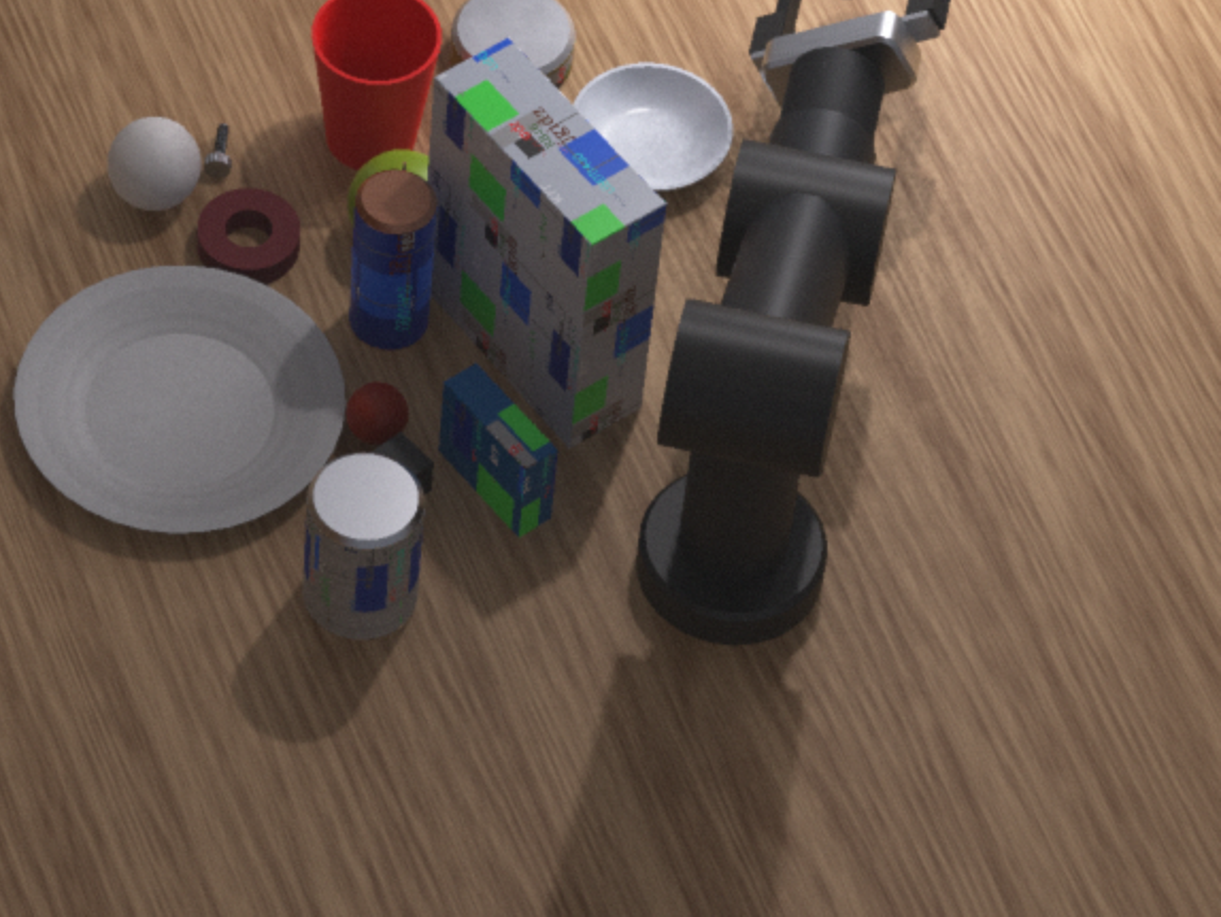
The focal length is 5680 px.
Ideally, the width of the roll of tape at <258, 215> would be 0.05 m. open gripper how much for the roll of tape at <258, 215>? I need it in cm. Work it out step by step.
Distance from the camera ≈ 380.3 cm
Opposite edges: (198, 218), (298, 247)
Span in the image = √((298 - 198)² + (247 - 218)²) = 104 px
Actual span = distance from the camera · span in the image / focal length = 380.3 · 104 / 5680 = 7.0 cm
